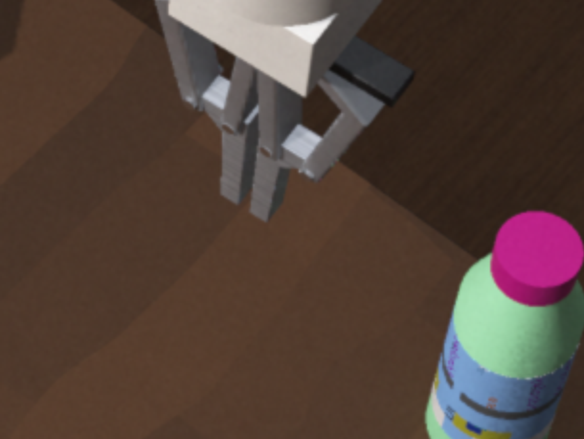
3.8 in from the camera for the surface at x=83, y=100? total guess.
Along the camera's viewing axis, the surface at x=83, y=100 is 56.8 in out.
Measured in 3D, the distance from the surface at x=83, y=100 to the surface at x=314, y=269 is 4.4 in.
